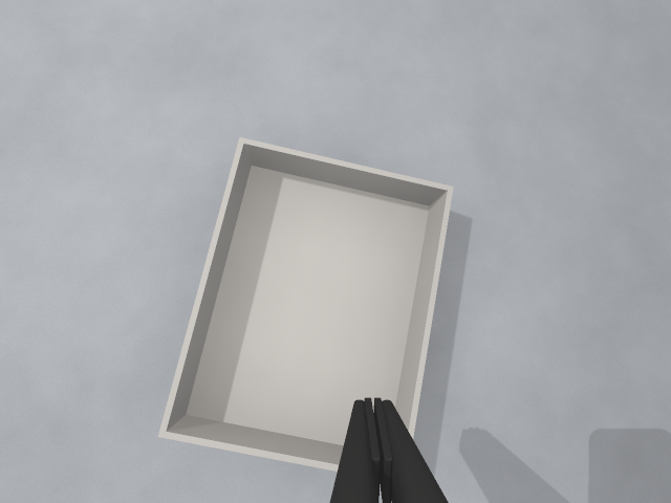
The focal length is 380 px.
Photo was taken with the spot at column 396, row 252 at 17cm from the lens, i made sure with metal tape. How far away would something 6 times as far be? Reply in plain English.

Going by the figure you gave, it's 102cm.

